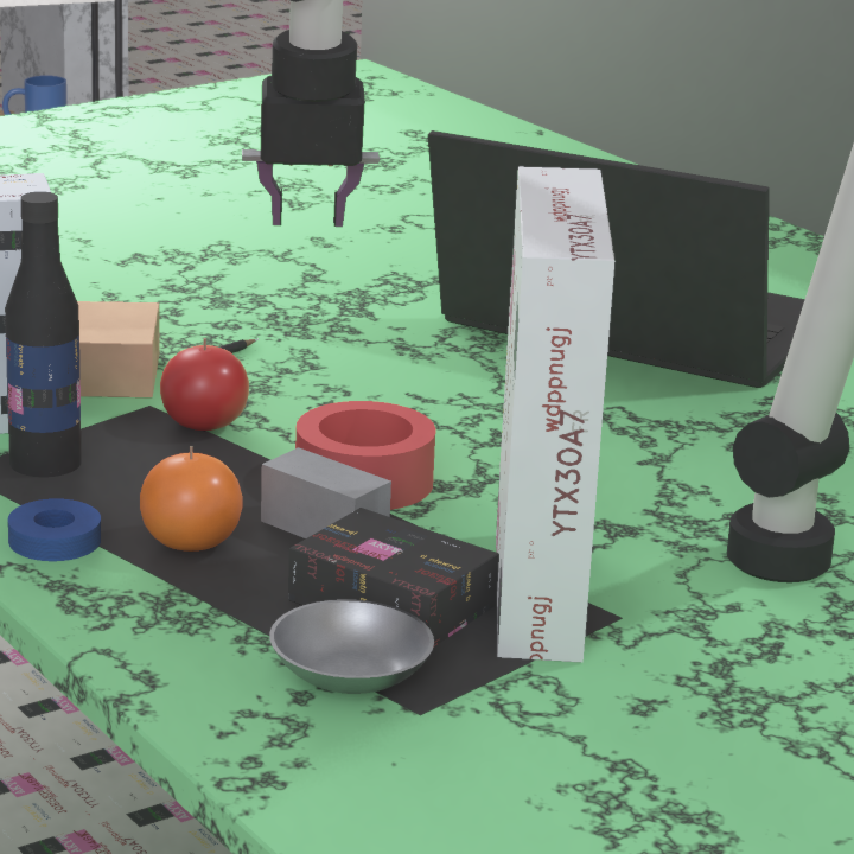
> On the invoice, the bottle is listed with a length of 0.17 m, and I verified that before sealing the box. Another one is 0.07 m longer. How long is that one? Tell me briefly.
That would be 0.24 m.
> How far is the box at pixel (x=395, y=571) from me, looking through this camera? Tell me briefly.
The range from the camera to the box at pixel (x=395, y=571) is 1.21 m.
